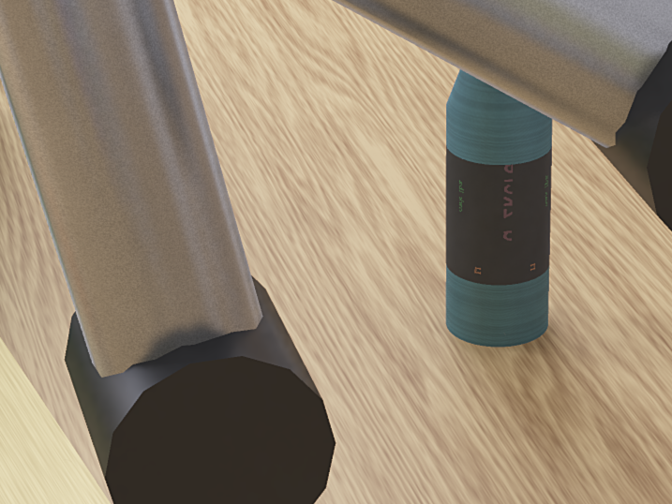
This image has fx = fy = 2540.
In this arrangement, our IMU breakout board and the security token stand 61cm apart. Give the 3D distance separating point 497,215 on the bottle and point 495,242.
1.6cm.
